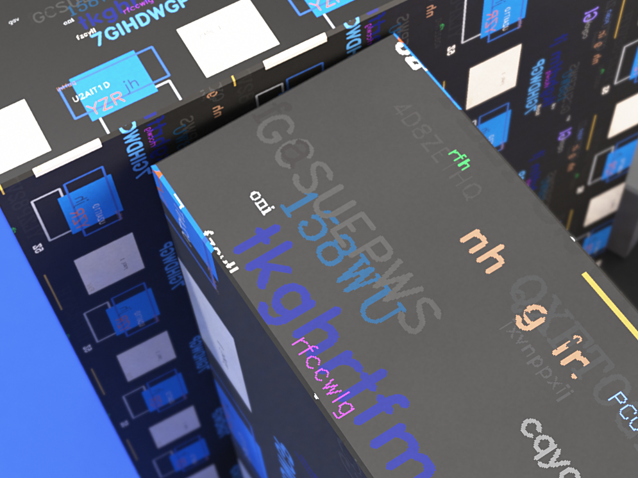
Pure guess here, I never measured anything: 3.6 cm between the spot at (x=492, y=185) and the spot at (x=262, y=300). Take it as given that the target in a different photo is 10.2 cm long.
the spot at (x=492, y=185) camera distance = 24.7 cm.
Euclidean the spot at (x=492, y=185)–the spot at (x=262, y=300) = 5 cm.
